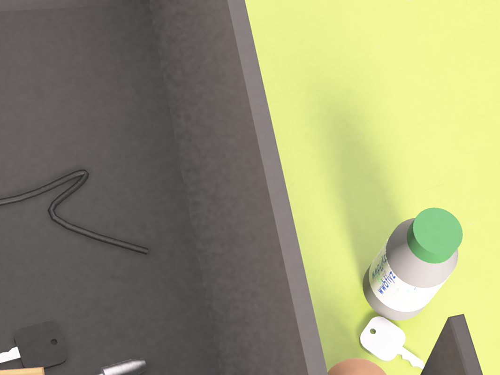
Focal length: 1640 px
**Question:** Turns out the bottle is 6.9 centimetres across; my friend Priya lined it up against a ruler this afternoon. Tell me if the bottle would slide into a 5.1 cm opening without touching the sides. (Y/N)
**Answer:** N

